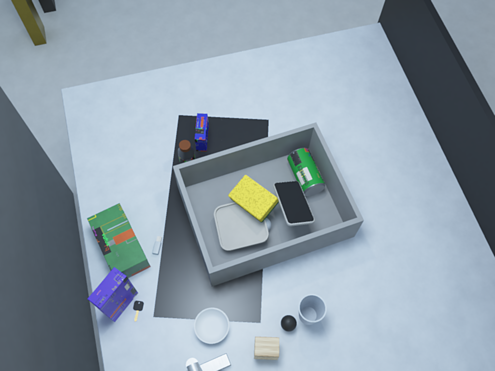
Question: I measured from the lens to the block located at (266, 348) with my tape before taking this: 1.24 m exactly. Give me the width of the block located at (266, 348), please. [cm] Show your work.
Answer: Distance = 124.0 cm (given)
Edges: (254, 347), (279, 348)
Apparent size = sqrt((279 - 254)^2 + (348 - 347)^2) = 25 px
Focal length: about 530 px
Actual size = distance * apparent size / focal length = 124.0 * 25 / 530 = 5.8 cm
